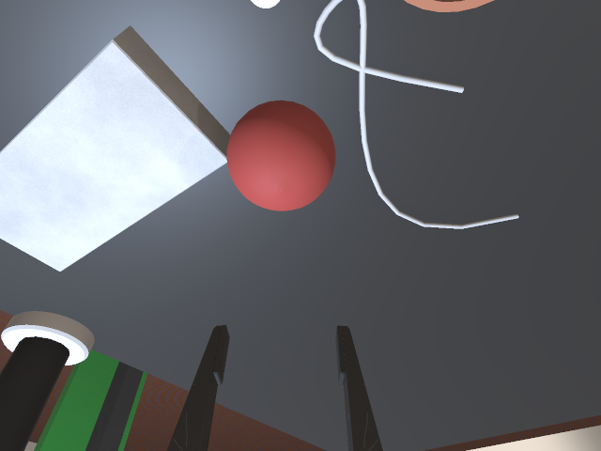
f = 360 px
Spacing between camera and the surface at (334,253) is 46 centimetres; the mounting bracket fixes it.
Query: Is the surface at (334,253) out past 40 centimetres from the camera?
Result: Yes.
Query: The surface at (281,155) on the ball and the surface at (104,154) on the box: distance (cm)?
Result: 16.7
